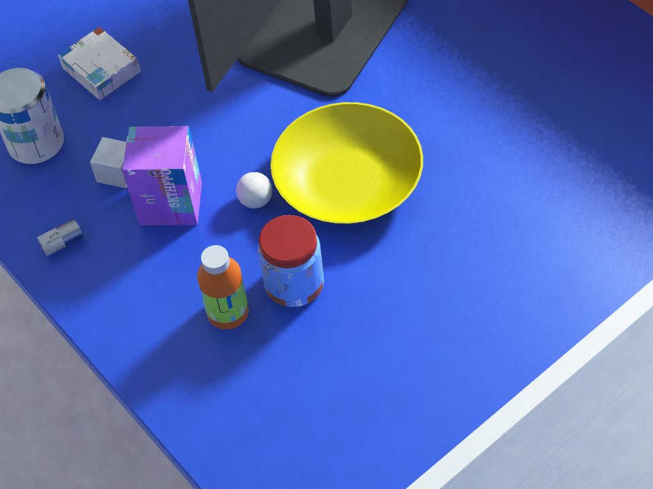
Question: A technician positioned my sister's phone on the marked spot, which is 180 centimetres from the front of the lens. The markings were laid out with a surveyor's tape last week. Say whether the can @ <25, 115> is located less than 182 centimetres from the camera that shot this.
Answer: yes

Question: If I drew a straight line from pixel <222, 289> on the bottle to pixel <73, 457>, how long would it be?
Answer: around 87 centimetres

